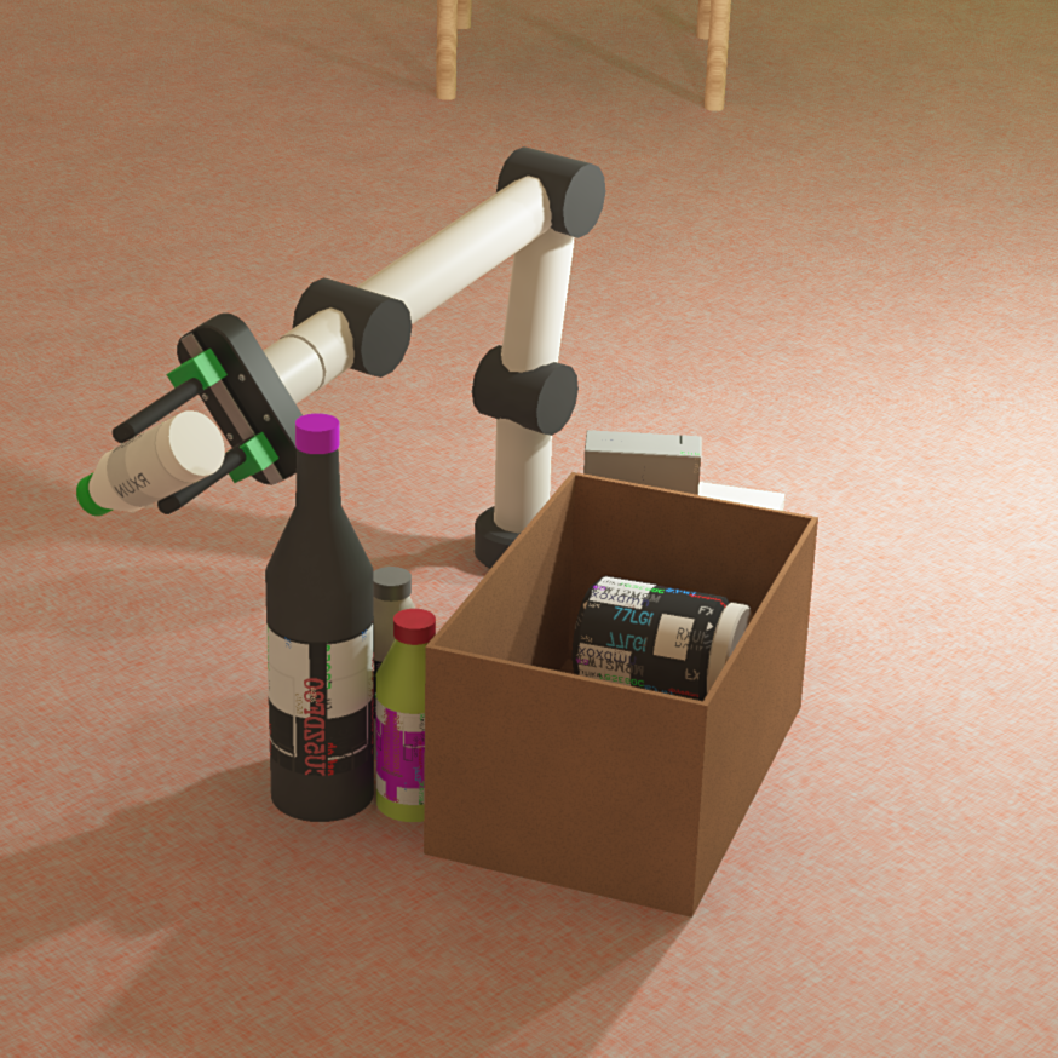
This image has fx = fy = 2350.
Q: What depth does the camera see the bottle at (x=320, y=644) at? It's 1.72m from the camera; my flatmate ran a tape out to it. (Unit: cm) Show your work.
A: Distance from the camera = 172.0 cm (as stated)
There's nothing to calculate: the depth is 172.0 cm.
